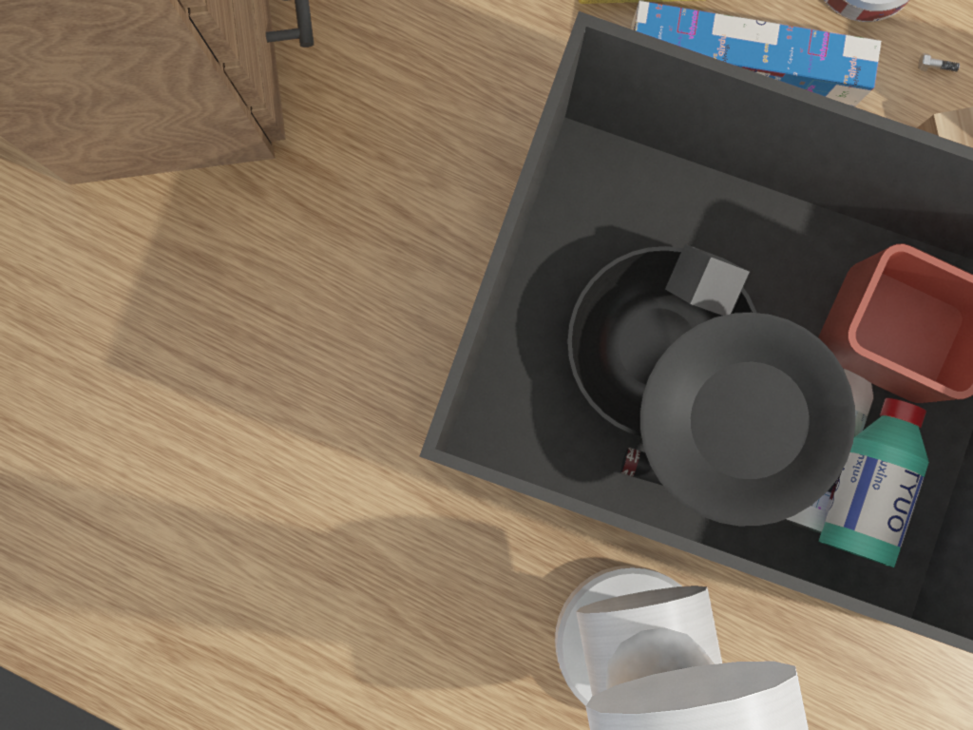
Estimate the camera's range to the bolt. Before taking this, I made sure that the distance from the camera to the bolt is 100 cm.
100 cm
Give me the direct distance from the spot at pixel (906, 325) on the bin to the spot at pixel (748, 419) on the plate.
14.8 cm
